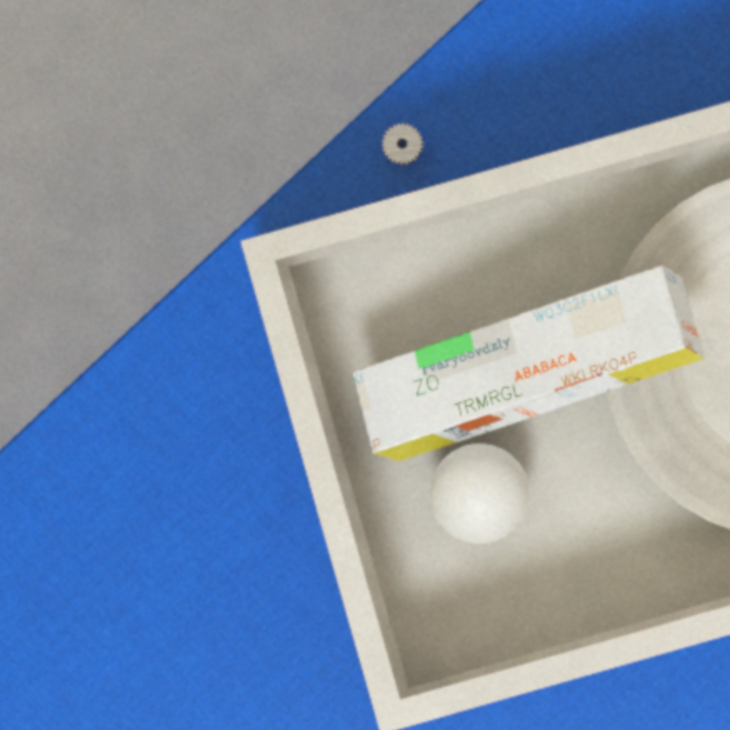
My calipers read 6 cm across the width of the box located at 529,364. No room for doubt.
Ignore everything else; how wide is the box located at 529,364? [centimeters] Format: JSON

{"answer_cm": 6}

